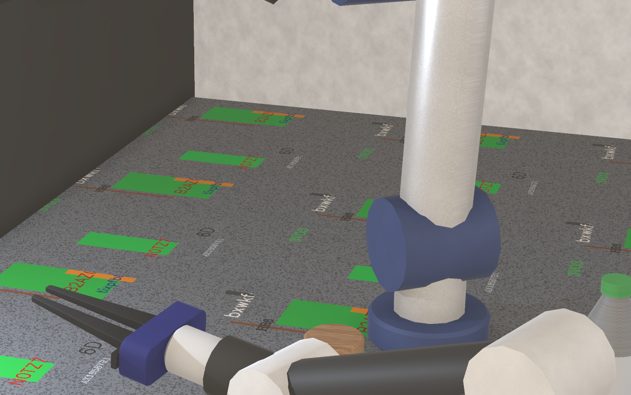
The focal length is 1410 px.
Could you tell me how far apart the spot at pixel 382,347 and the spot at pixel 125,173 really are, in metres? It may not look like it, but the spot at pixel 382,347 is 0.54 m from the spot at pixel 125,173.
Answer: 0.54 m
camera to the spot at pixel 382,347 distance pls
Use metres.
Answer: 1.22 m
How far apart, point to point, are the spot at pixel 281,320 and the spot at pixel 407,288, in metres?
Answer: 0.14 m
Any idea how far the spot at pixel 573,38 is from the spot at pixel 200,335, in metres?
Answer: 2.31 m
